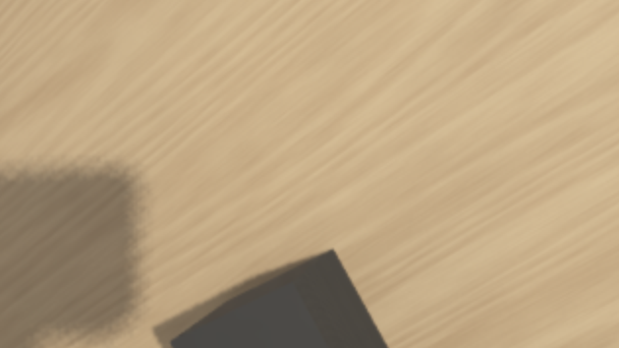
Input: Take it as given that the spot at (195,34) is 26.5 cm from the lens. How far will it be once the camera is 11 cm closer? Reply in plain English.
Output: Going by the figure you gave, it's 15.5 cm.
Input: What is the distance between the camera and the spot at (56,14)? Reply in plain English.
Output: The spot at (56,14) is at a depth of 28 cm.
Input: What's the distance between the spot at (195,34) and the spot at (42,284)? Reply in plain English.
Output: From the spot at (195,34) to the spot at (42,284) it is 12.1 cm.
